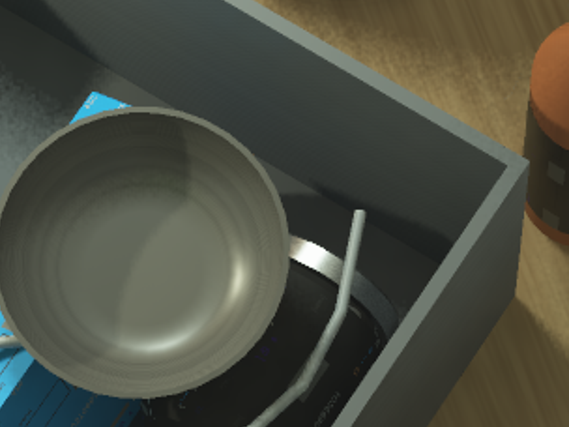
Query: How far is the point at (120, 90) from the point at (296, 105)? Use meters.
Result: 0.14 m
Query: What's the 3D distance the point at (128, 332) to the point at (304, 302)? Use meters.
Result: 0.09 m
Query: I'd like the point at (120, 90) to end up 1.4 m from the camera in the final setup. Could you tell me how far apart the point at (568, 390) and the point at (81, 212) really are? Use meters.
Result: 0.27 m
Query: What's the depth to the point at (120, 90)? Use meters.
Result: 2.35 m
